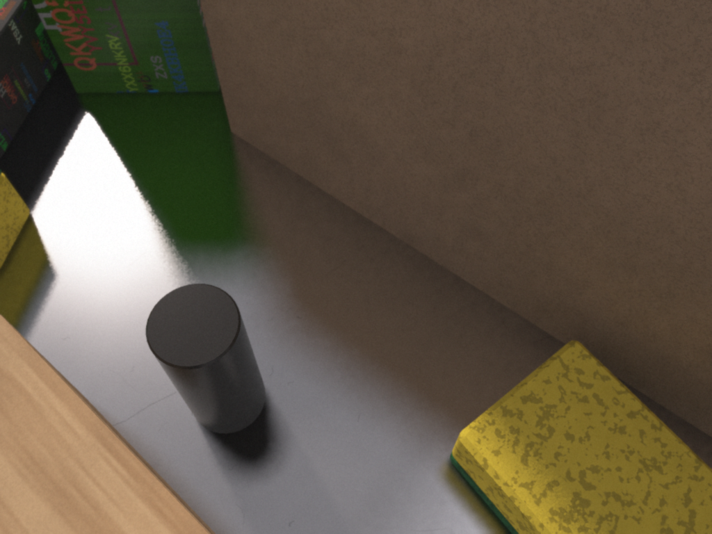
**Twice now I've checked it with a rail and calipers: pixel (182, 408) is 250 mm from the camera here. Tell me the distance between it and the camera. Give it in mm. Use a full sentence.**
The distance from the camera to pixel (182, 408) is 250 mm.

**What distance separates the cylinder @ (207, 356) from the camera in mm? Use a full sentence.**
The camera is separated from the cylinder @ (207, 356) by 193 mm.

